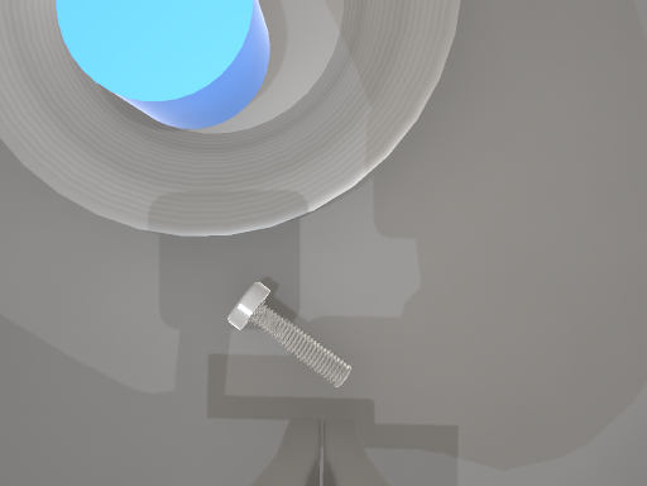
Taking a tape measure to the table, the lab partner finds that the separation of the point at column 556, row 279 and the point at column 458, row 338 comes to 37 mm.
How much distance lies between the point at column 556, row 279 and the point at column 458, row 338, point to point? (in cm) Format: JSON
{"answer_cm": 3.7}
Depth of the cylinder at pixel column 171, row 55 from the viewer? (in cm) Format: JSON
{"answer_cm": 9.8}
